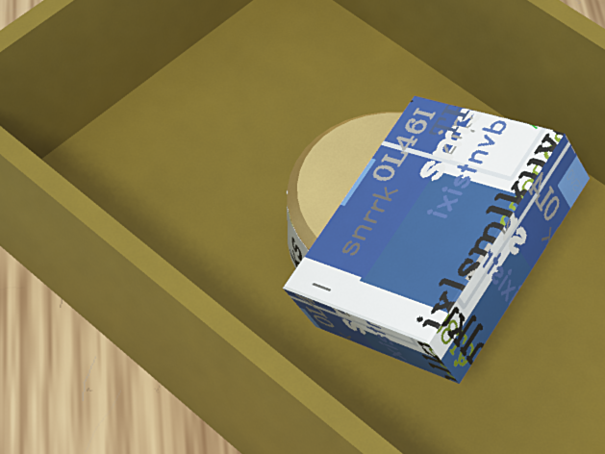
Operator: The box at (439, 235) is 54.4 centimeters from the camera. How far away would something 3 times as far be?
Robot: 163.2 centimeters
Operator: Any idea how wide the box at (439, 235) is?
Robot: Roughly 7.3 centimeters
